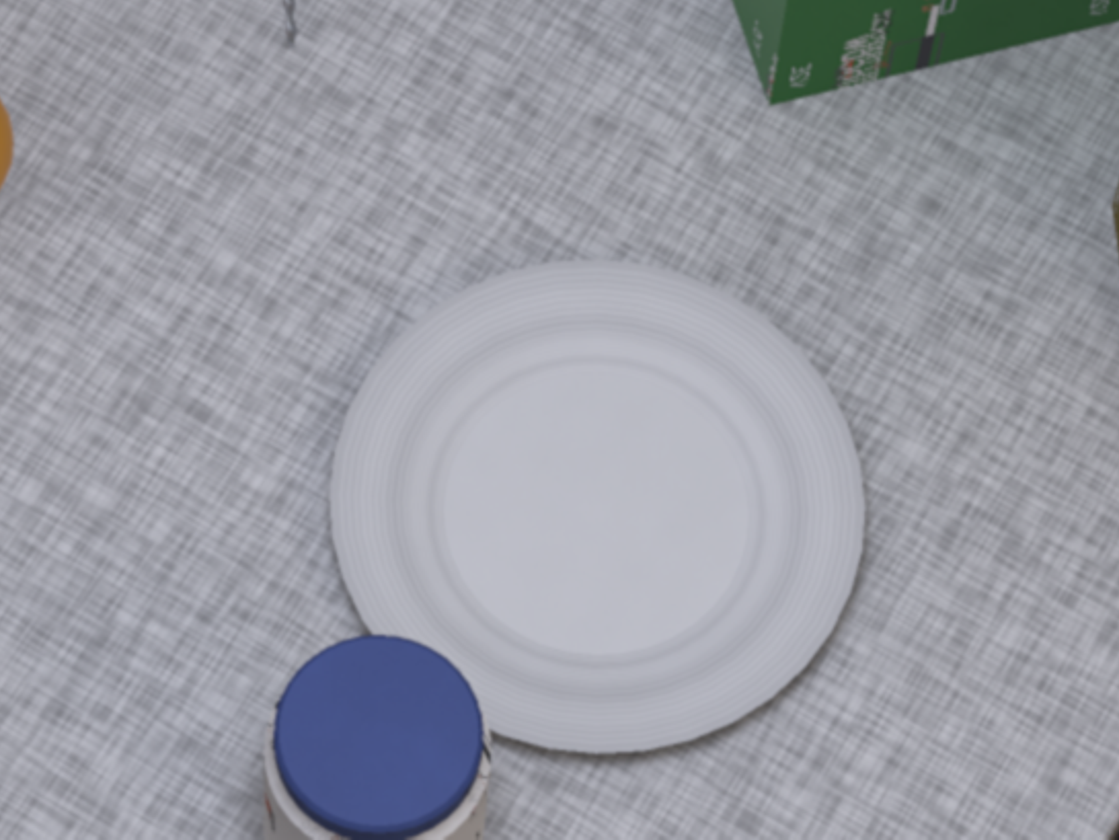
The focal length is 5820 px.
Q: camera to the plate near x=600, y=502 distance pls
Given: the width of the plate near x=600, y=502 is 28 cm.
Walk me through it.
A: Real size = 28.0 cm (given)
Endpoints: (397, 336), (804, 666)
Size in pixels = sqrt((804 - 397)^2 + (666 - 336)^2) = 524 px
Distance from the camera = focal length * real size / size in pixels = 5820 * 28.0 / 524 = 311.0 cm
